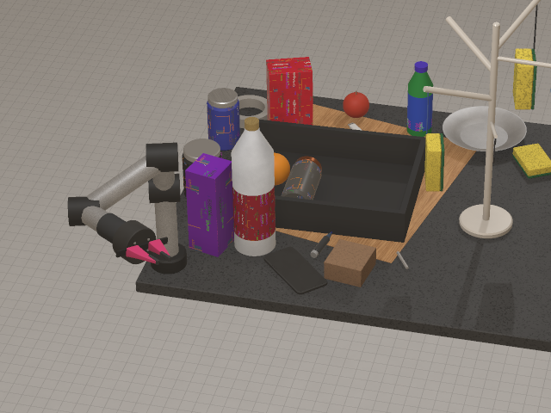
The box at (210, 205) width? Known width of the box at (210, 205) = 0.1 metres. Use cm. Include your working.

Actual span ≈ 10.0 cm (from the question)
There's nothing to calculate: the width is 10.0 cm.
